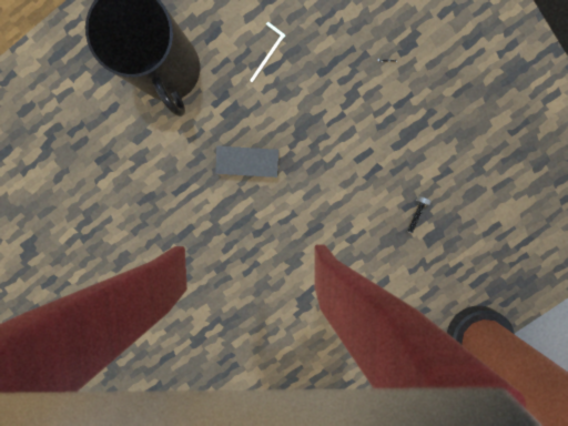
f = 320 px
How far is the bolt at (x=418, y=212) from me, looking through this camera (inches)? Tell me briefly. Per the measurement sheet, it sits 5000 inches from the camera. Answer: That 5000 inches doesn't fit this picture. I'd estimate 17.5 inches.
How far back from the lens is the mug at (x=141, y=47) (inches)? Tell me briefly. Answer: That's 17 inches.
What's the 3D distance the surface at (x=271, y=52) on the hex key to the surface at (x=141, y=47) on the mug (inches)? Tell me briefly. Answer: 6.9 inches
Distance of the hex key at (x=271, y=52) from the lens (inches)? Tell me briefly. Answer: Approximately 17 inches.
